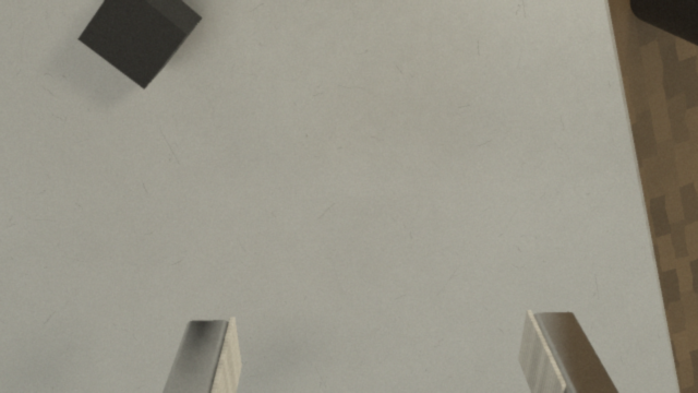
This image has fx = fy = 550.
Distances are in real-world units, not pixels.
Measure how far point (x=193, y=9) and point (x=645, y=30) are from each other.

Around 33.4 inches

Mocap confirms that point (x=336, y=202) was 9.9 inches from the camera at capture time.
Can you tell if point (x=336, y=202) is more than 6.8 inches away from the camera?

Yes

